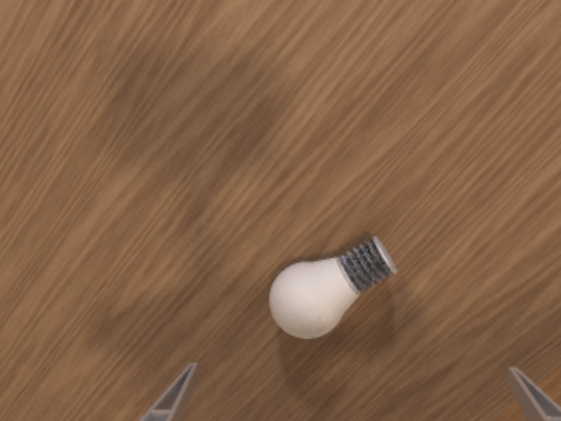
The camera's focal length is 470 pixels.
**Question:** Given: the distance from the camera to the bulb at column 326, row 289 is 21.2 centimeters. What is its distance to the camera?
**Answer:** 21.2 centimeters

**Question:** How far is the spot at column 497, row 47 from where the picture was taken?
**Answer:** 20.7 centimeters

